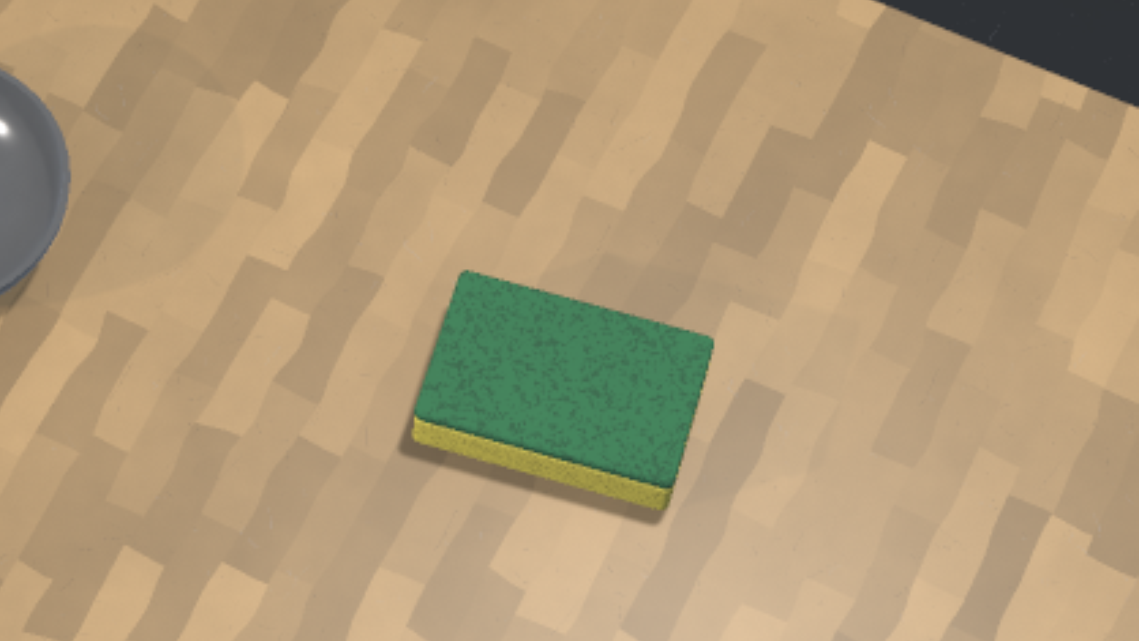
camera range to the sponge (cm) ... 132
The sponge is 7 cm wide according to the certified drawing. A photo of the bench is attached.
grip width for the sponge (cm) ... 7
